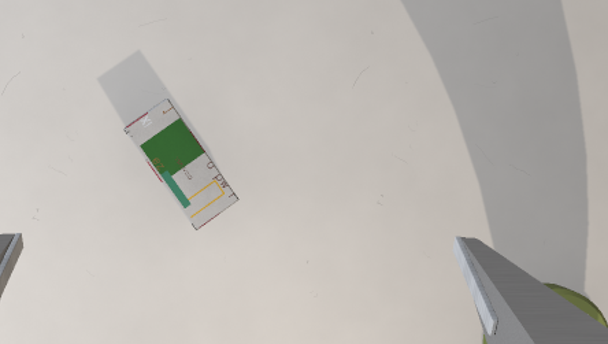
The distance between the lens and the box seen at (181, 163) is 42.7 centimeters.
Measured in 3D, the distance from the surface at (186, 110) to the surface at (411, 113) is 15.7 centimeters.
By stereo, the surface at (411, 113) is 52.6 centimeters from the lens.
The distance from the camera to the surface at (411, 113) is 52.6 centimeters.
